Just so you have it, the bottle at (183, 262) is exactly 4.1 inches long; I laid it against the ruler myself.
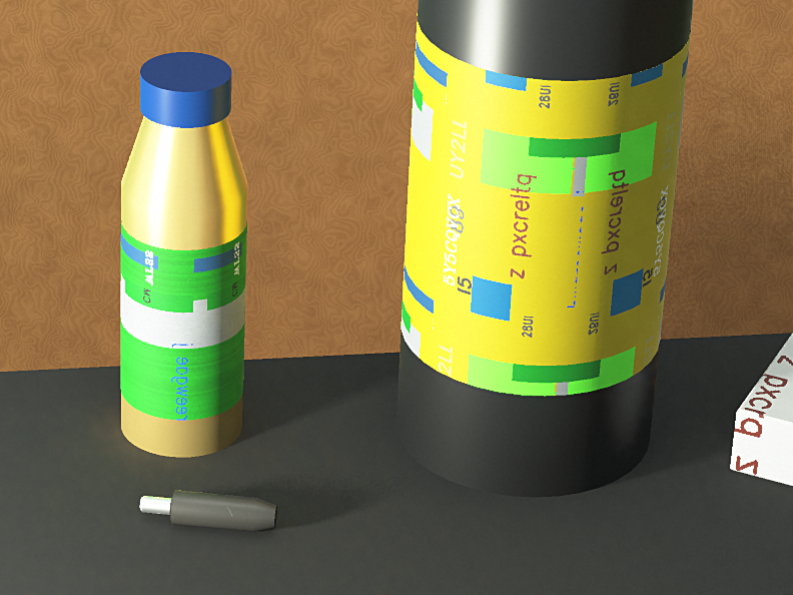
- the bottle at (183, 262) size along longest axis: 4.1 inches
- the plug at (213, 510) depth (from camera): 32.4 inches
